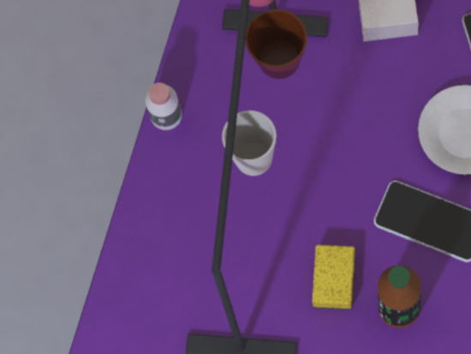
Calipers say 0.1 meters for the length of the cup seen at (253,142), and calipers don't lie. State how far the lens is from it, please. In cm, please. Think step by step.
True size = 10.0 cm (as stated)
Opposite edges: (251, 175), (258, 112)
Size in pixels = sqrt((258 - 251)^2 + (175 - 112)^2) = 63 px
Focal length ≈ 2170 px
Depth = focal length * true size / size in pixels = 2170 * 10.0 / 63 = 344.4 cm
